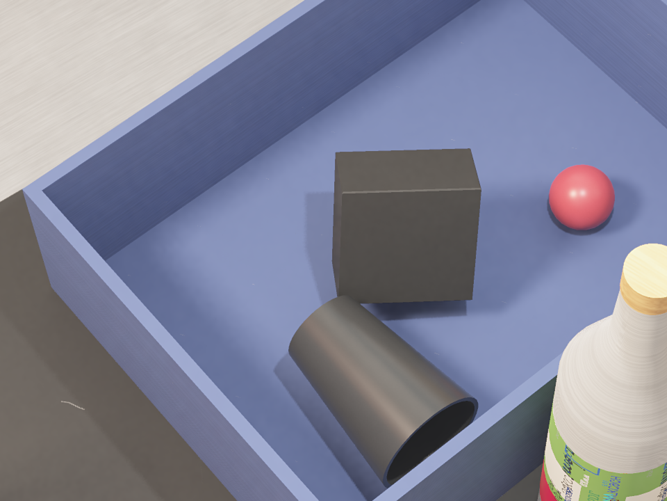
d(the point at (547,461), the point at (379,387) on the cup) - 11 cm
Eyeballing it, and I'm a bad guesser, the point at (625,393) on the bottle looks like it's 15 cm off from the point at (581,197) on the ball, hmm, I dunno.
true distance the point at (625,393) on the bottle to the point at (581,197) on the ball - 29 cm
